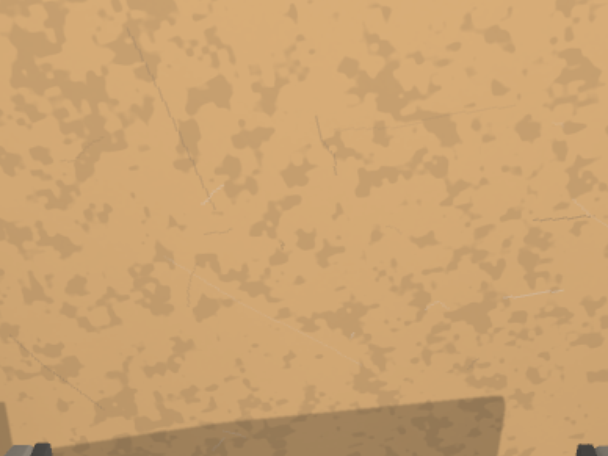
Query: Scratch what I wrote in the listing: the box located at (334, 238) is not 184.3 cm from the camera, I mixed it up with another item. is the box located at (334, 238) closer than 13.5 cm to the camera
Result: yes
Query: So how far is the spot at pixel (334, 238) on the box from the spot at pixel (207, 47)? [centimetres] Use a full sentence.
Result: A straight line from the spot at pixel (334, 238) on the box to the spot at pixel (207, 47) would be 2.9 cm long.
